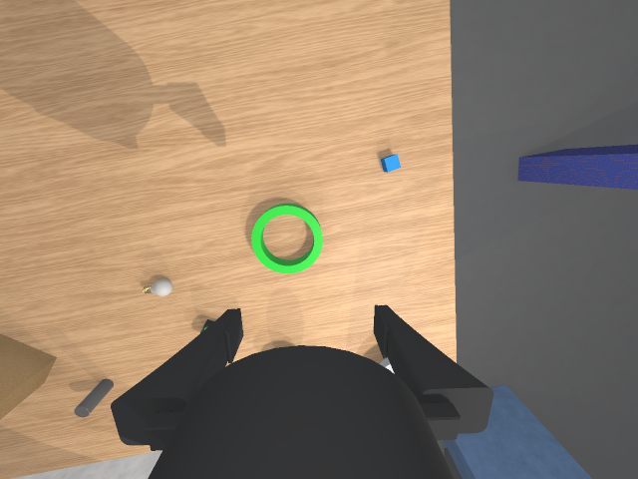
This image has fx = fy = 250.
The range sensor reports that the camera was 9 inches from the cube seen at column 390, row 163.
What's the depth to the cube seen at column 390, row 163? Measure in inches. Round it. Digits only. 9
